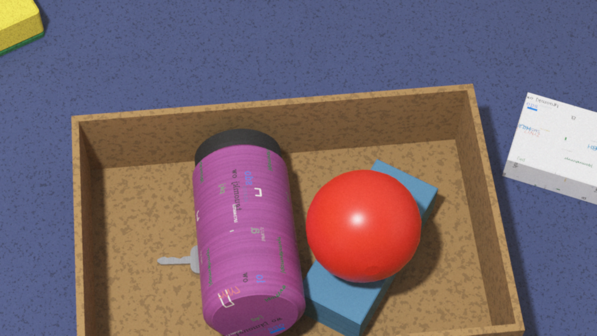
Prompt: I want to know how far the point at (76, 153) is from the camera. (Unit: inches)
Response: 36.4

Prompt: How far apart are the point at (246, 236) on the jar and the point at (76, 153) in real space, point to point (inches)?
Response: 5.6

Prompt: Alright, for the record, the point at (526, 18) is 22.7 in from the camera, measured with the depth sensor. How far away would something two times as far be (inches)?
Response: 45.4

